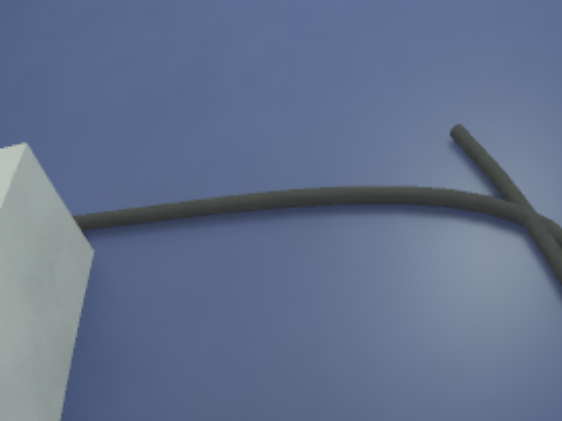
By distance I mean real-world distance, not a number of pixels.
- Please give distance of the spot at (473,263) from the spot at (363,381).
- 0.059 m or so.
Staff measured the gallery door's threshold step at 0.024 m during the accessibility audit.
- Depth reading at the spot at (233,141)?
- Estimated at 0.266 m.
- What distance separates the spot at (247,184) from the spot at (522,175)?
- Estimated: 0.113 m.
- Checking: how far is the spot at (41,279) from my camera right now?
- Roughly 0.188 m.
